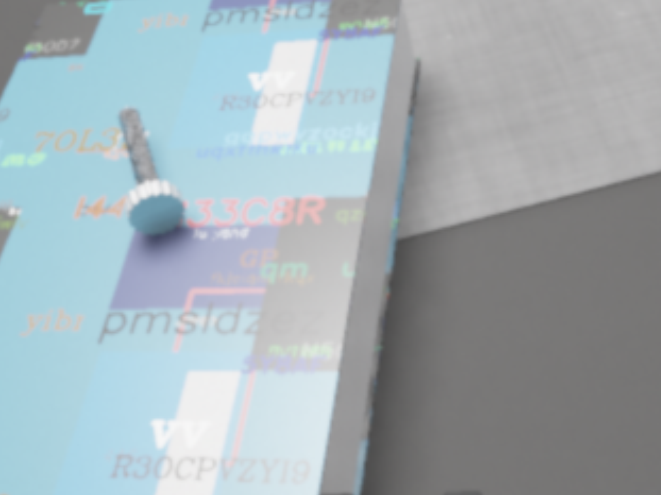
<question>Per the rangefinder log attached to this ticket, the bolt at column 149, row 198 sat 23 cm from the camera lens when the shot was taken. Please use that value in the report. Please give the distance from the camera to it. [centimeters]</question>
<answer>23</answer>
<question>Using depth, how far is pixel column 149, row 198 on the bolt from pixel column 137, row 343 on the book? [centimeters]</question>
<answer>3.2</answer>
